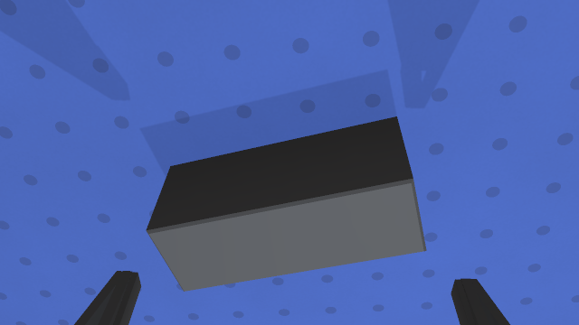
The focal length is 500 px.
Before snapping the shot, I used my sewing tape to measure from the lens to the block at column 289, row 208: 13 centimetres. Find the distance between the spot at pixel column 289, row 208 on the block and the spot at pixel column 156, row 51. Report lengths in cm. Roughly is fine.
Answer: Approximately 6 centimetres.
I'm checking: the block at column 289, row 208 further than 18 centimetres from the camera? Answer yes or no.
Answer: No.
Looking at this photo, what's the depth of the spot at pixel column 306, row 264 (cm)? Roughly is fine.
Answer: Approximately 14 centimetres.
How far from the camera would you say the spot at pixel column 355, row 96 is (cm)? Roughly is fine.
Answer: Approximately 15 centimetres.
